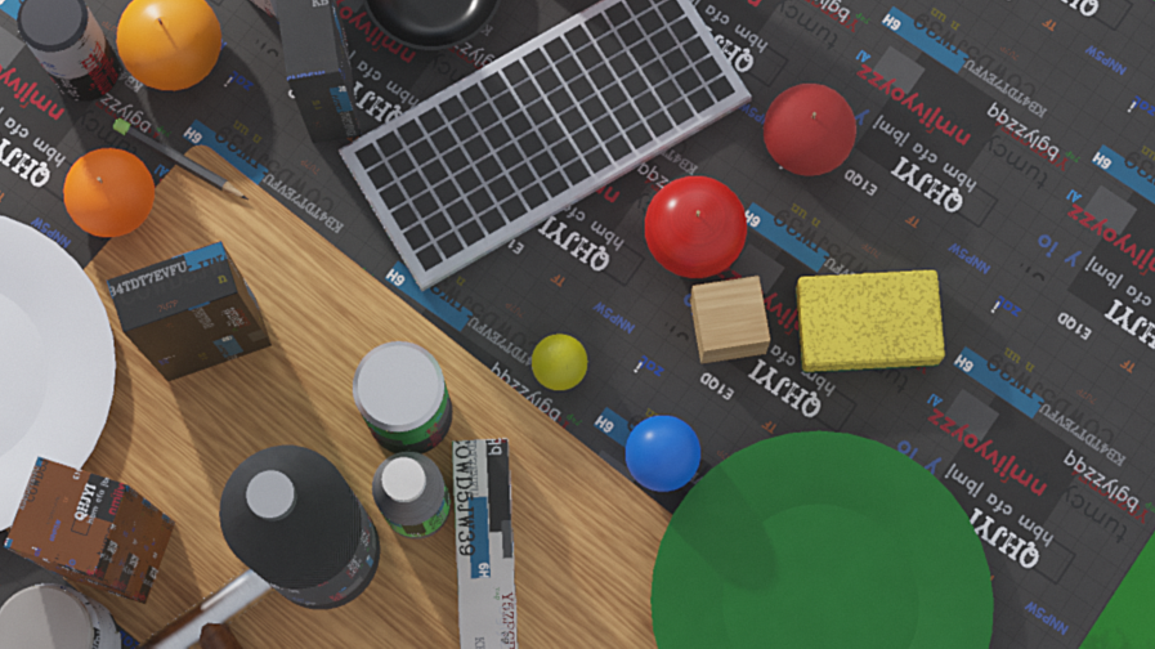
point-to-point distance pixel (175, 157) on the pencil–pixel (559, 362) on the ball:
0.35 m
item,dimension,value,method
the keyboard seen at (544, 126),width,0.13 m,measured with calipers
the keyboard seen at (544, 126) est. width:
0.13 m
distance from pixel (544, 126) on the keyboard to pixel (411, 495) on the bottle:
0.34 m
